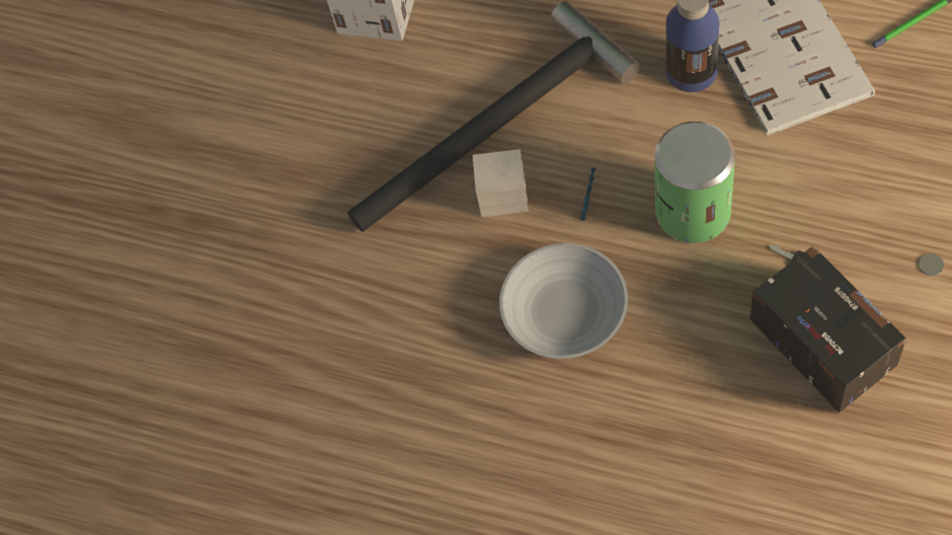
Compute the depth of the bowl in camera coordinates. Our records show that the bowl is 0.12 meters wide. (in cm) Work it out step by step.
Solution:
Actual span ≈ 12.0 cm (from the question)
Edge pixels: (499, 300), (627, 300)
Apparent span = 627 − 499 = 128 px
Focal length ≈ 1480 px
Distance = focal length × actual span ÷ apparent span = 1480 × 12.0 ÷ 128 = 138.8 cm
